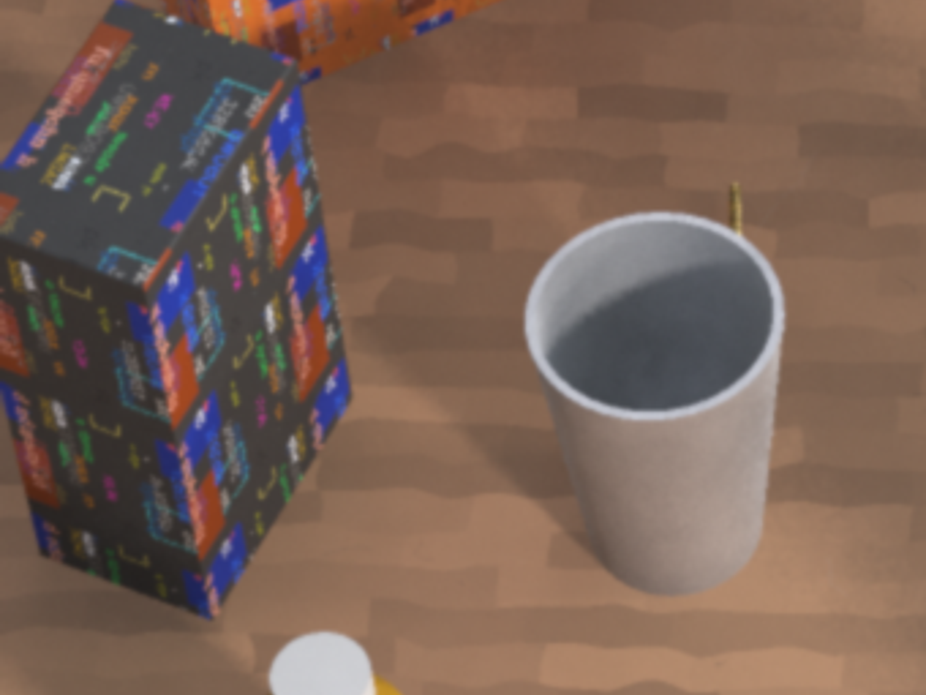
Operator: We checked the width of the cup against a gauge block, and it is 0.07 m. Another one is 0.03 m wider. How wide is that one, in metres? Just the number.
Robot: 0.1
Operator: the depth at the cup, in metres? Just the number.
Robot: 1.94
